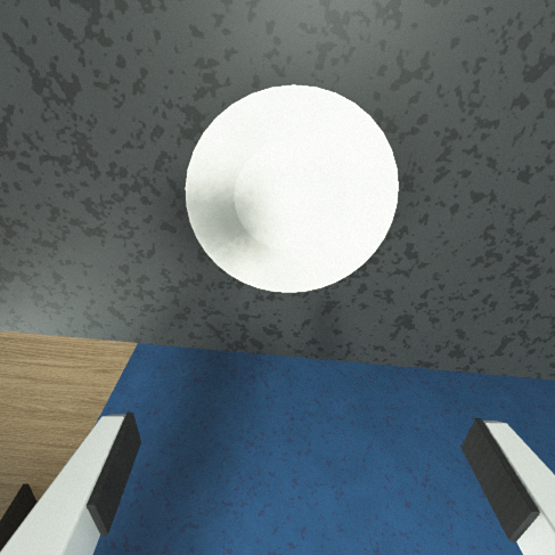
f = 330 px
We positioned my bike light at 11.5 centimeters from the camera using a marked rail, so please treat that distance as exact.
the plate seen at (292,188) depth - 22.9 centimeters
